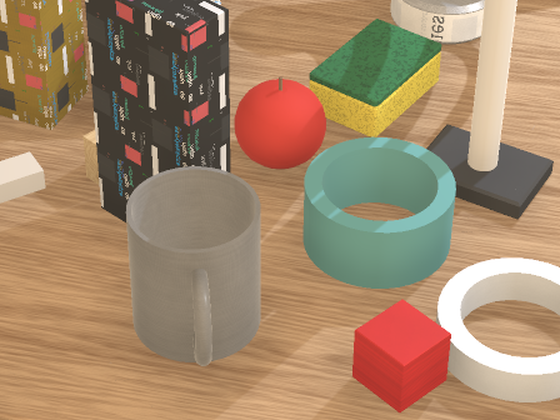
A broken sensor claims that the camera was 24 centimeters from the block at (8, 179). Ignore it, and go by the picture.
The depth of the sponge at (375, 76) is 117.6 centimeters.
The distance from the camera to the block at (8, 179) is 111.2 centimeters.
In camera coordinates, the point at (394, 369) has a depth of 95.4 centimeters.
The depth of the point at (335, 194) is 110.2 centimeters.
